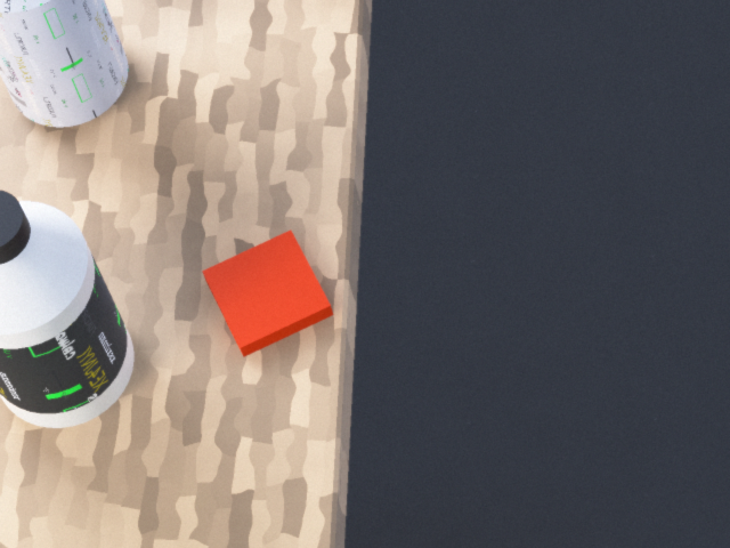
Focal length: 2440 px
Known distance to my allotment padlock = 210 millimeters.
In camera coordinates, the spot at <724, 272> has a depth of 2031 millimeters.
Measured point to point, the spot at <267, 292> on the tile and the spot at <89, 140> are 135 millimeters apart.
